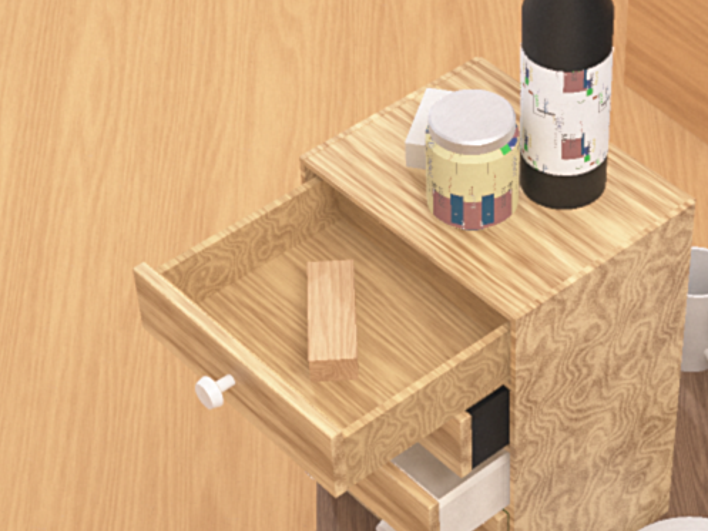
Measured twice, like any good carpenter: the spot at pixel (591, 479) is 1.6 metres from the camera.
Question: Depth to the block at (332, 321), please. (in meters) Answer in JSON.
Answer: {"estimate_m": 1.48}

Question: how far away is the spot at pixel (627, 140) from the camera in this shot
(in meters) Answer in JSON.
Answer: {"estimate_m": 2.99}

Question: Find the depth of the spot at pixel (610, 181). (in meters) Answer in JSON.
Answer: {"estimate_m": 1.5}

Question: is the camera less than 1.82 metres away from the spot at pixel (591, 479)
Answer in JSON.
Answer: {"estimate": true}

